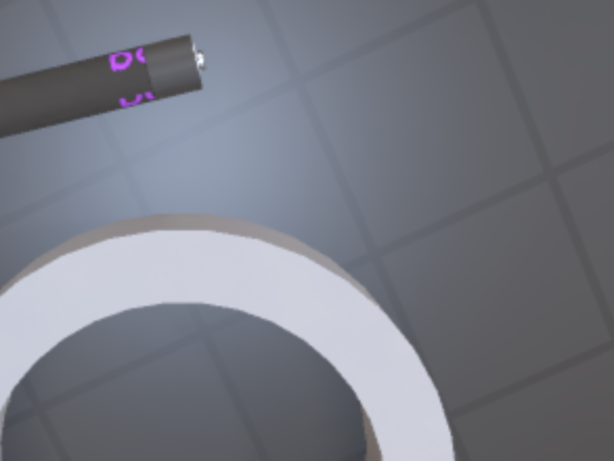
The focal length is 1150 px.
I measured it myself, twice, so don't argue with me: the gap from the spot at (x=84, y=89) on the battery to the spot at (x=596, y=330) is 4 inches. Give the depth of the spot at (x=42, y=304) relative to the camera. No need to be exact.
7 inches

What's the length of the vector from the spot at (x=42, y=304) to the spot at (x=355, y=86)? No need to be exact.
3 inches

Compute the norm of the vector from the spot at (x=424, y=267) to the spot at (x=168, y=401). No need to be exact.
2 inches

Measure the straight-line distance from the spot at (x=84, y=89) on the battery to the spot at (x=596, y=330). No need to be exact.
4 inches

